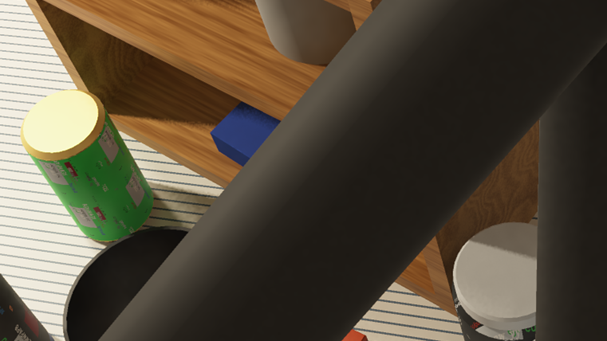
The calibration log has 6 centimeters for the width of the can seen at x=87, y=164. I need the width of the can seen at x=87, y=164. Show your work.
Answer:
Actual size = 6.0 cm (from the question)
No estimate is needed, so the answer is 6.0 cm.
